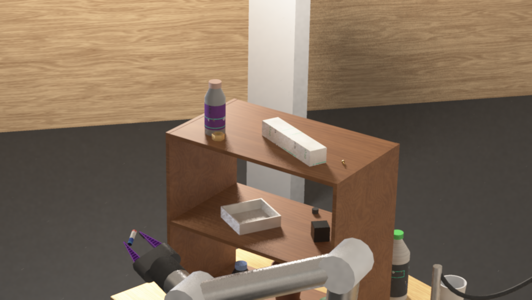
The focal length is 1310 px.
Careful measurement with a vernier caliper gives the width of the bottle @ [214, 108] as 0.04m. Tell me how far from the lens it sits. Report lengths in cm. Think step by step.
Actual span = 4.0 cm (as stated)
Endpoints: (204, 107), (225, 107)
Apparent span = 225 − 204 = 21 px
Distance = focal length × actual span ÷ apparent span = 1310 × 4.0 ÷ 21 = 249.5 cm
